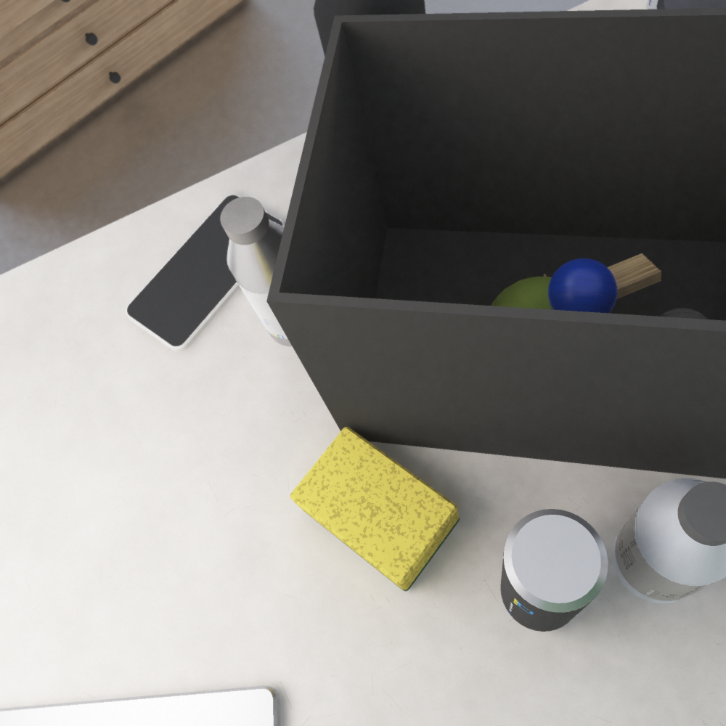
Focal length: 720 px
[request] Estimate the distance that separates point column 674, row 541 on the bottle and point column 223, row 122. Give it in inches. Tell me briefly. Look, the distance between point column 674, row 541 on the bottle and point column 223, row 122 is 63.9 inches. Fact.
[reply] It comes to 63.9 inches.
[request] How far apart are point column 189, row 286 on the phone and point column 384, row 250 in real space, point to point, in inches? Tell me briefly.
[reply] 6.9 inches
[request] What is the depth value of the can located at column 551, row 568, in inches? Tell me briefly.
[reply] The camera is 14.7 inches from the can located at column 551, row 568.
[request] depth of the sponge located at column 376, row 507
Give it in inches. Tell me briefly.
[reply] 19.7 inches.
